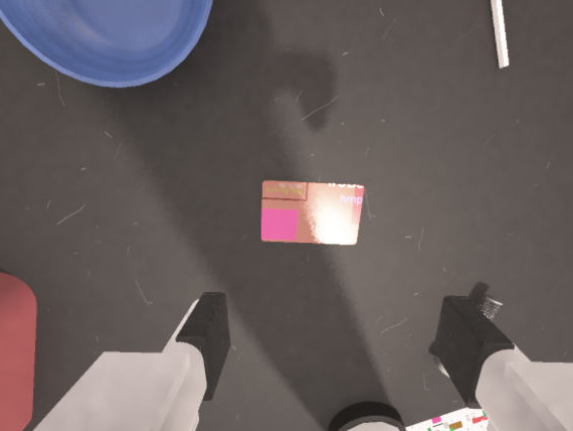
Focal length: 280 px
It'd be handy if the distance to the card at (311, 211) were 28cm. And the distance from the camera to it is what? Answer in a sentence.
Along the camera's viewing axis, the card at (311, 211) is 24.1cm out.
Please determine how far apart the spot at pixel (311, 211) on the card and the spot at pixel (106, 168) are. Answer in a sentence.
Going straight from the spot at pixel (311, 211) on the card to the spot at pixel (106, 168) covers 17cm.
